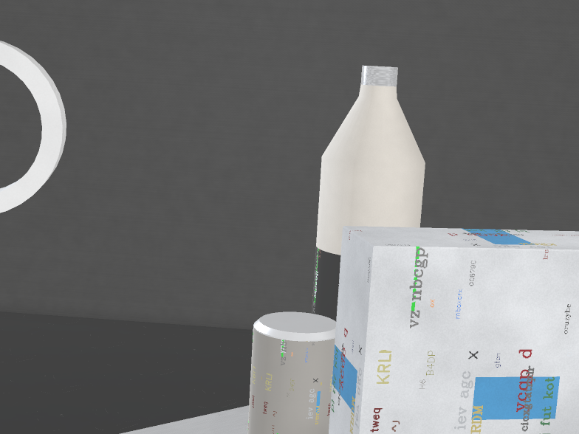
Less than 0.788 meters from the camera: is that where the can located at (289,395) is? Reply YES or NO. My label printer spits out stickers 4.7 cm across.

YES

